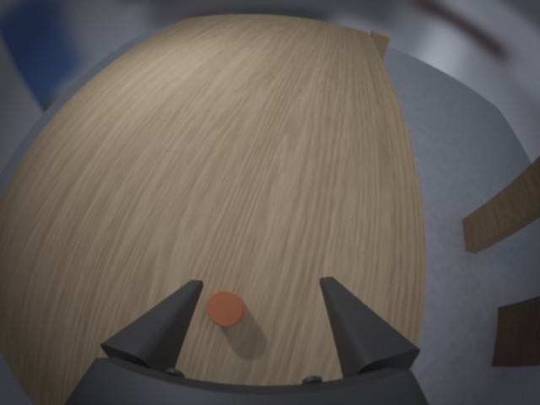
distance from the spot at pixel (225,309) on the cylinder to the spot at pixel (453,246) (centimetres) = 154
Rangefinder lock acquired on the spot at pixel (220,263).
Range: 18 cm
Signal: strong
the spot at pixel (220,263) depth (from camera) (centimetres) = 18
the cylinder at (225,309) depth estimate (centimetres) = 14
